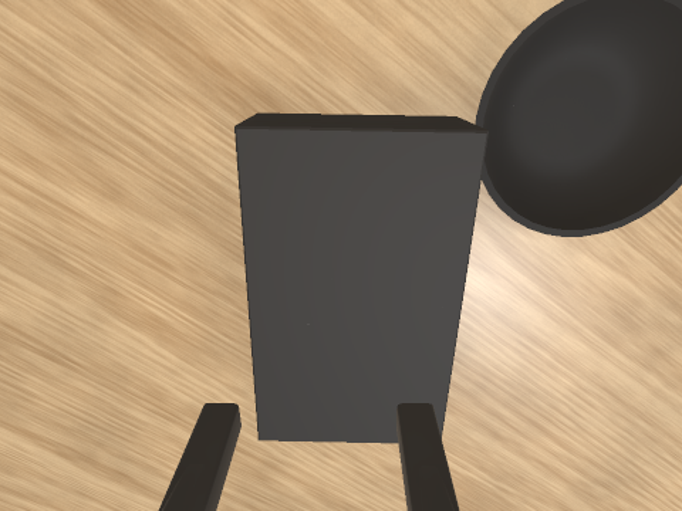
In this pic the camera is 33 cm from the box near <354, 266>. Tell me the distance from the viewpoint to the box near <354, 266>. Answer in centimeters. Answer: 33
